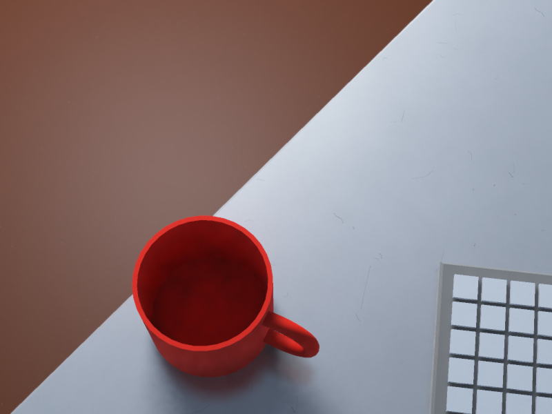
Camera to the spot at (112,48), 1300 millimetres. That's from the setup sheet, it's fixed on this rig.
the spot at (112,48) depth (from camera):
1300 millimetres
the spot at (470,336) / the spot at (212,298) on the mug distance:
141 millimetres
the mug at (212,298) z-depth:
554 millimetres
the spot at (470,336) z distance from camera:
535 millimetres
